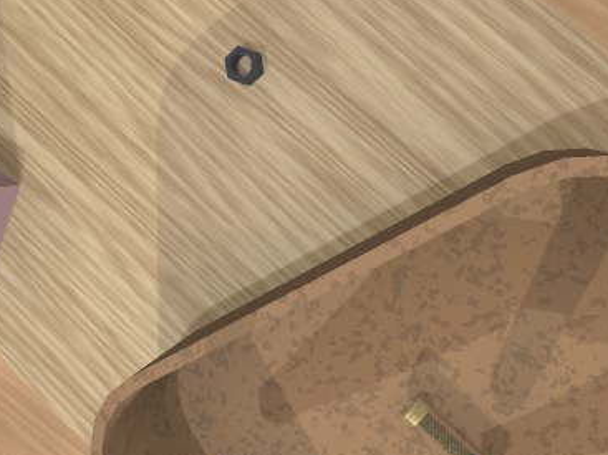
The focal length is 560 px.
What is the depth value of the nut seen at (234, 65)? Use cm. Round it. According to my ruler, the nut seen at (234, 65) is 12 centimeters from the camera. 12 centimeters
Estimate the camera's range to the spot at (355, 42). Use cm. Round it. 11 centimeters
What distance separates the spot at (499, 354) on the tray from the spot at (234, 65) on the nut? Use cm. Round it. 8 centimeters
